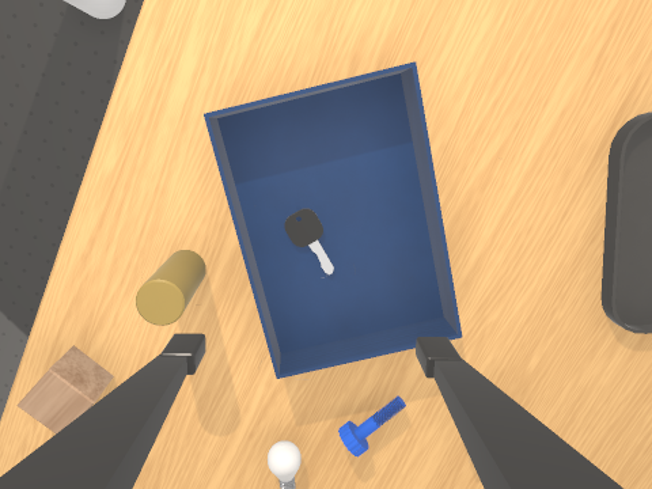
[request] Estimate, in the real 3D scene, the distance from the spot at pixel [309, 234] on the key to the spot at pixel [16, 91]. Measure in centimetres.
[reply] 82.8
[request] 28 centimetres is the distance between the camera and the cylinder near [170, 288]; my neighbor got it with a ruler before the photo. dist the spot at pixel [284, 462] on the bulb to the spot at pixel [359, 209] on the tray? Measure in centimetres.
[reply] 20.2
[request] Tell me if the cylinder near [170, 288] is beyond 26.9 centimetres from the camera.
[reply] yes
